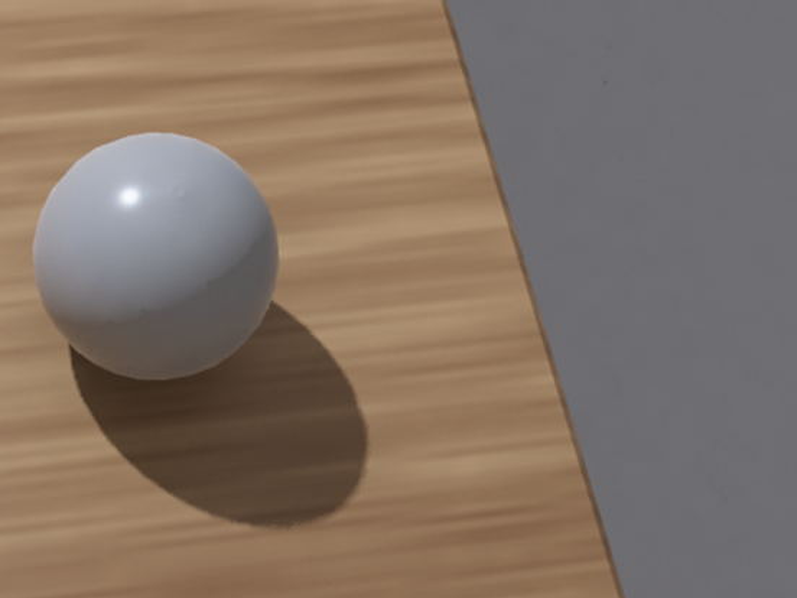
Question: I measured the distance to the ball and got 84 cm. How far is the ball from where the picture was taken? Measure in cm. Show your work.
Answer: Distance ≈ 84.0 cm (your figure)
There's nothing to calculate: the depth is 84.0 cm.
